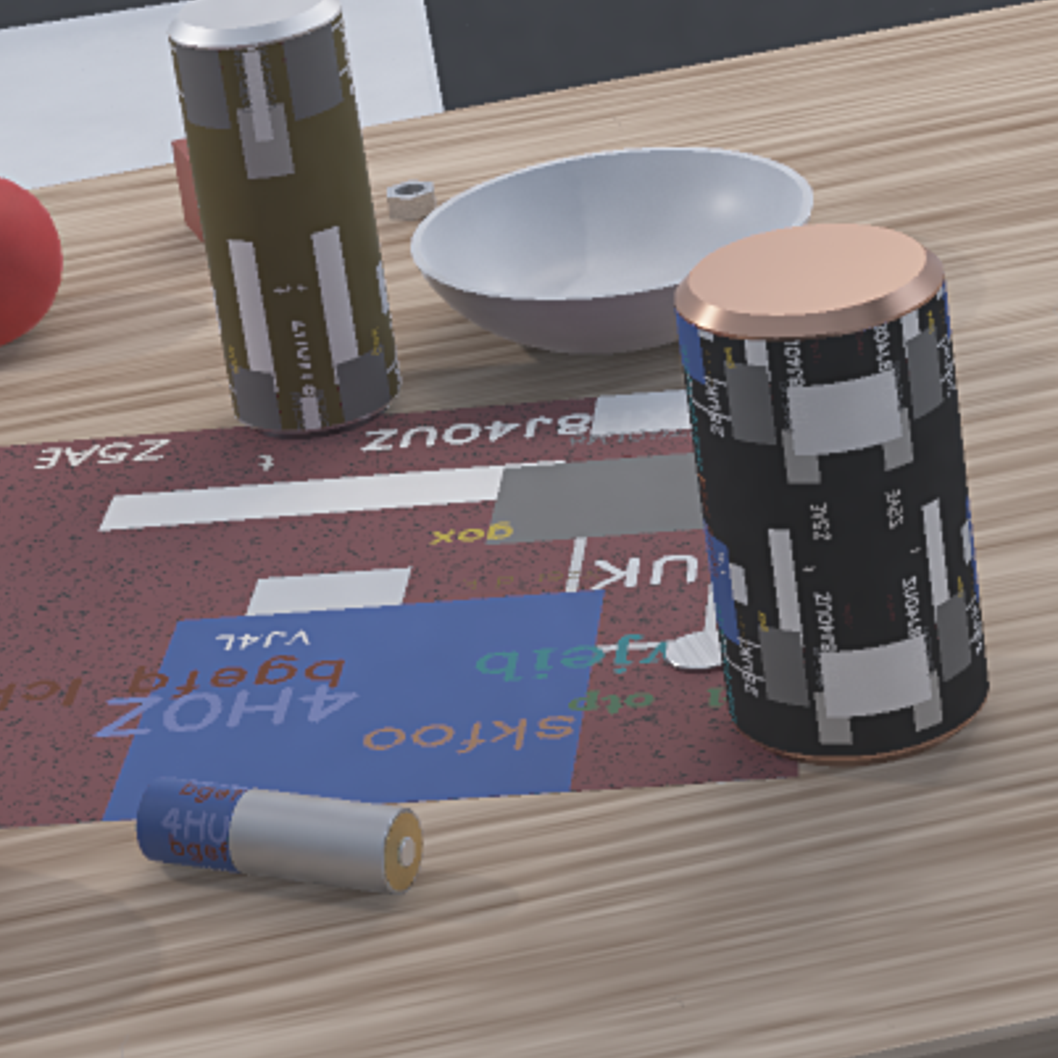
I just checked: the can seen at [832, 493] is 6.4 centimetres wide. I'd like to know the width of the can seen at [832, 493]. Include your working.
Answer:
Physical size = 6.4 cm (your figure)
There's nothing to calculate: the width is 6.4 cm.
